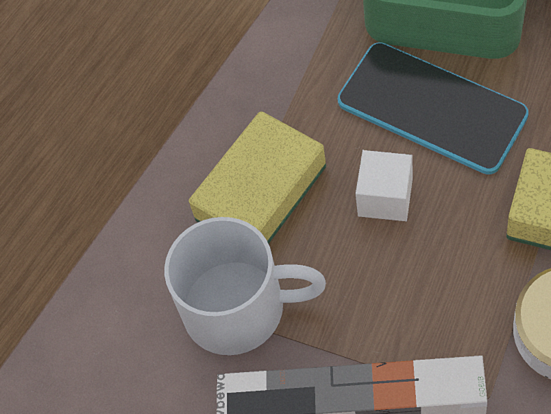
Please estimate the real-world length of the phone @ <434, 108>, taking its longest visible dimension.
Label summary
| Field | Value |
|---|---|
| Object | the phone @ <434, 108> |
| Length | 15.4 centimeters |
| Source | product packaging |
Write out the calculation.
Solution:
Real size = 15.4 cm, as given
No estimate is needed, so the answer is 15.4 cm.
